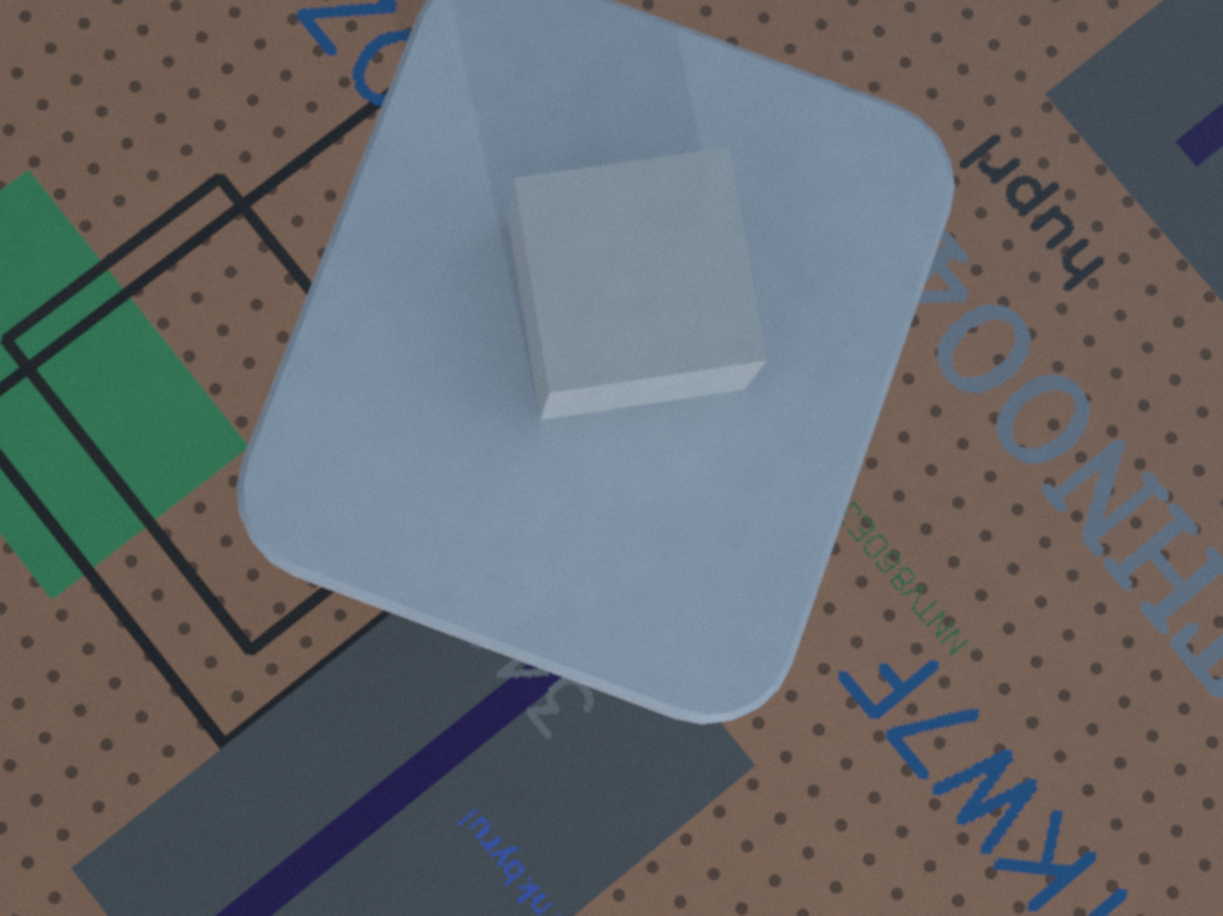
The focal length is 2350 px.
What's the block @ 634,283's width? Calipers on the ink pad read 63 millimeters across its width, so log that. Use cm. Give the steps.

Depth ≈ 30.8 cm
Endpoints: (522, 300), (748, 264)
Size in the image = √((748 - 522)² + (300 - 264)²) = 229 px
True size = depth × size in the image / focal length = 30.8 × 229 / 2350 = 3.0 cm
